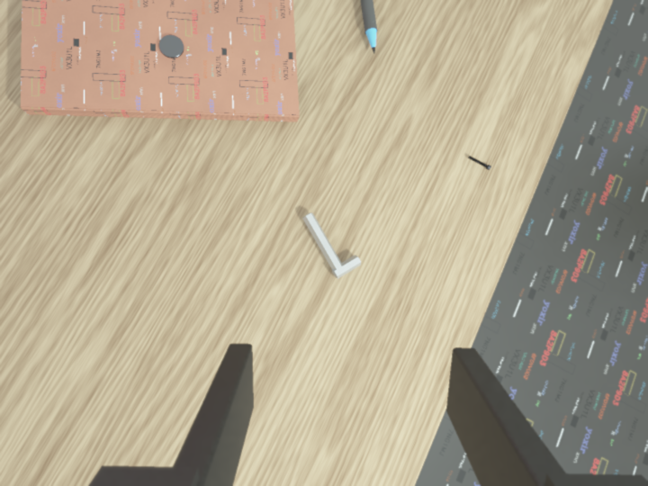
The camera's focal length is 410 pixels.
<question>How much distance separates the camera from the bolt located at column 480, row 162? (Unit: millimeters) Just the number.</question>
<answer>376</answer>
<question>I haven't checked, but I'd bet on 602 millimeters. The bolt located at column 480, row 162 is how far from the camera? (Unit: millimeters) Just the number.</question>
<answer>376</answer>
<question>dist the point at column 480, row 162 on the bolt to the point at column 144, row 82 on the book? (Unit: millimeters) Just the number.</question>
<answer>289</answer>
